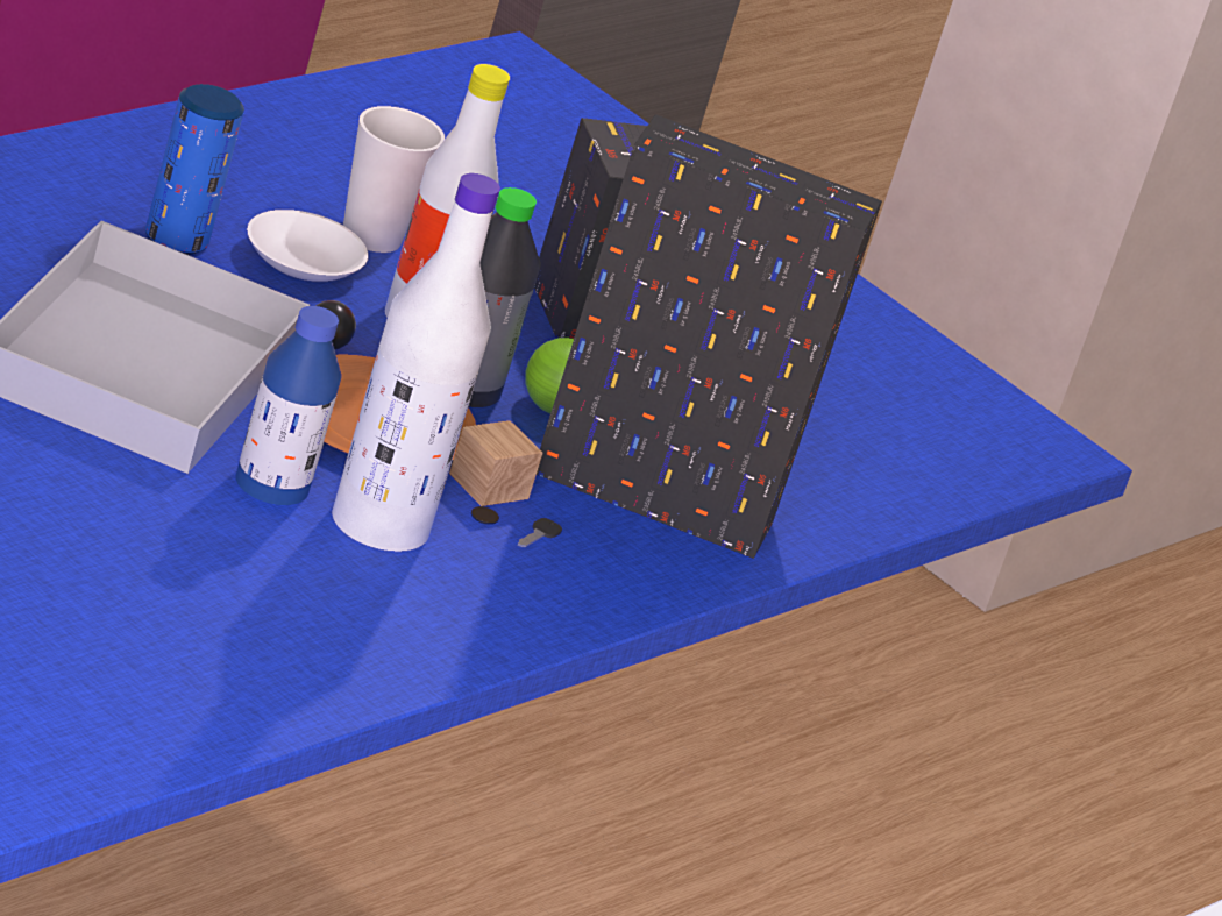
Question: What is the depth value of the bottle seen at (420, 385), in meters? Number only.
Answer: 3.63

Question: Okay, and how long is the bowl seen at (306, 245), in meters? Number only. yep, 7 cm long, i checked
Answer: 0.07

